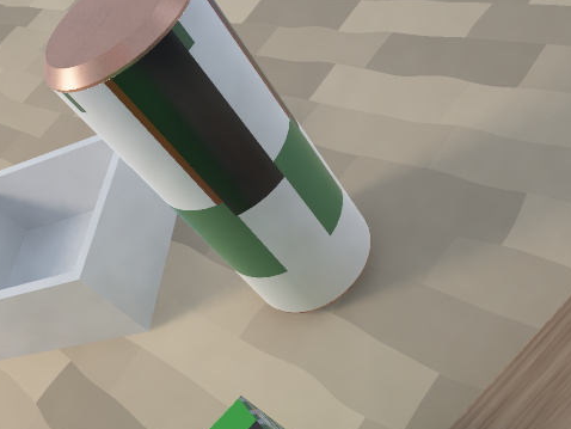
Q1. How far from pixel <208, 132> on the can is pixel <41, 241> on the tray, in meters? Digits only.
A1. 0.232

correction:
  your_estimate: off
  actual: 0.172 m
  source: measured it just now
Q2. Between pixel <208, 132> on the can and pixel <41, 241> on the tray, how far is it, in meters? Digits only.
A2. 0.172

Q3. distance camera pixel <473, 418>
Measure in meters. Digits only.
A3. 0.128

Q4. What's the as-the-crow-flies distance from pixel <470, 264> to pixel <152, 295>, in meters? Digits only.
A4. 0.11

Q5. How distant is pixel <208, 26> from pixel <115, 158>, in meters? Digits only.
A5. 0.108

